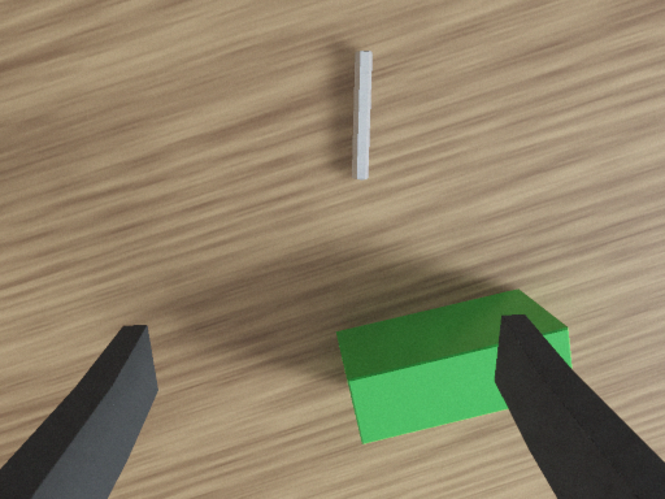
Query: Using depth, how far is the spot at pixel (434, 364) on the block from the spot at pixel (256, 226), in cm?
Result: 8.8 centimeters
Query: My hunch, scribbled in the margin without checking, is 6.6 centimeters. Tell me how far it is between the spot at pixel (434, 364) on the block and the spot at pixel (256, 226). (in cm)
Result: 8.8 centimeters
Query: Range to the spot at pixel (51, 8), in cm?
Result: 19.3 centimeters
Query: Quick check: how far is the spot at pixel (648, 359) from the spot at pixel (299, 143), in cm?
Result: 19 centimeters
